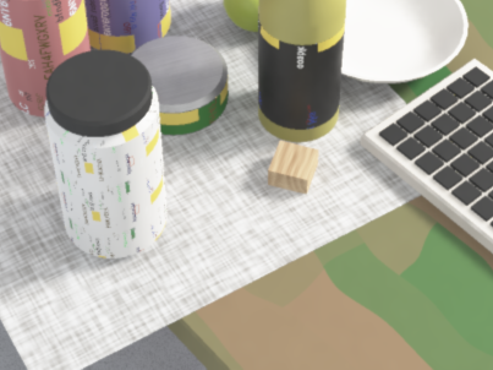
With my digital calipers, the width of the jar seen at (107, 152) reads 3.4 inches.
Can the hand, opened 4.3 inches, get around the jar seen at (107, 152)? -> yes
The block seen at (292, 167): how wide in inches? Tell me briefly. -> Width-wise, the block seen at (292, 167) comes in at 1.6 inches.
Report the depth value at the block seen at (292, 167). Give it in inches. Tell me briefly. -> The distance between the lens and the block seen at (292, 167) is 42.5 inches.
